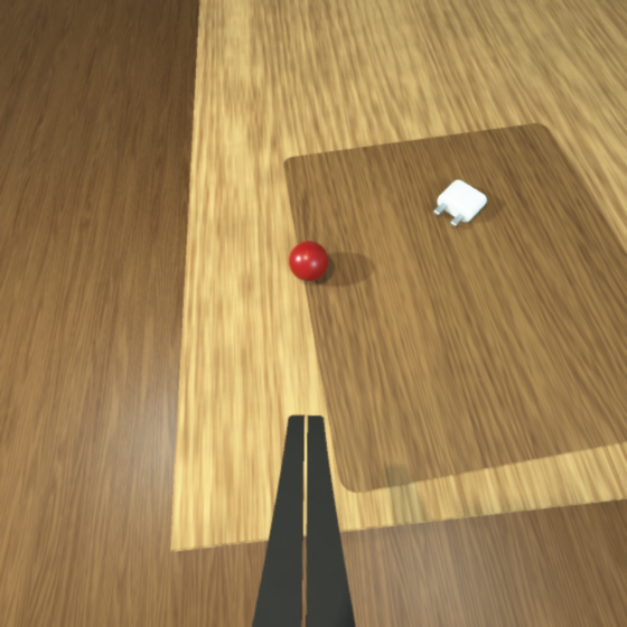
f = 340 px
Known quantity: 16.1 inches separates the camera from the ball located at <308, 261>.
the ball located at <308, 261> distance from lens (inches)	16.1
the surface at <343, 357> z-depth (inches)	16.2
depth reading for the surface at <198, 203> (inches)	20.2
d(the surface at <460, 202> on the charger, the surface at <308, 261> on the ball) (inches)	9.4
